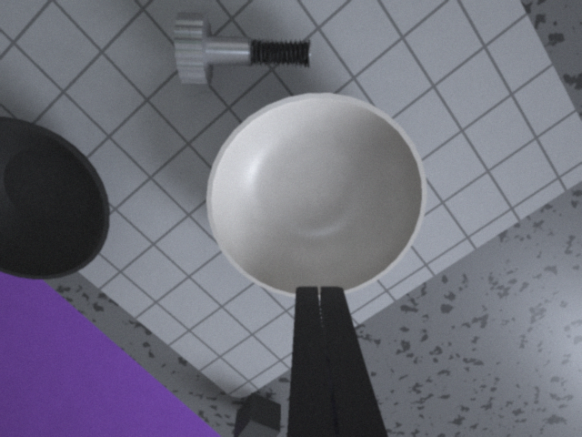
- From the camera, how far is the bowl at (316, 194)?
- 11 in.
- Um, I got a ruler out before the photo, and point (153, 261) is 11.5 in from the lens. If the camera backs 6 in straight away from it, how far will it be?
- 17.5 in.
